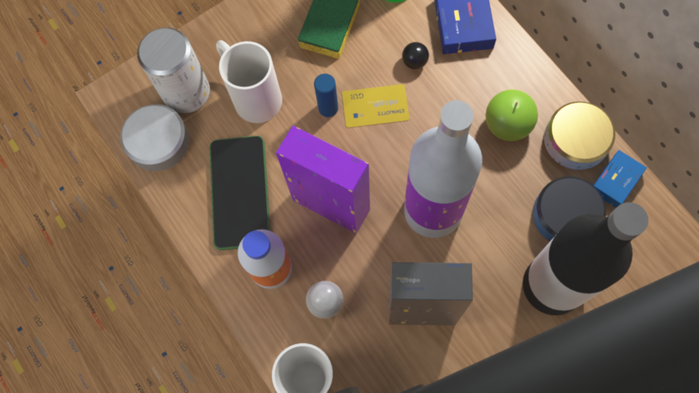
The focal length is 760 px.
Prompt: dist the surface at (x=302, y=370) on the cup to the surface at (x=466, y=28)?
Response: 50 centimetres.

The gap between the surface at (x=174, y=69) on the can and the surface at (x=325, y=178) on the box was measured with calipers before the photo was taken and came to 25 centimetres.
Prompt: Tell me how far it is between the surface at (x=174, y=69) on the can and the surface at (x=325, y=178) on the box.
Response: 25 centimetres.

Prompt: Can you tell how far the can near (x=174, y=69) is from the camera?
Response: 90 centimetres.

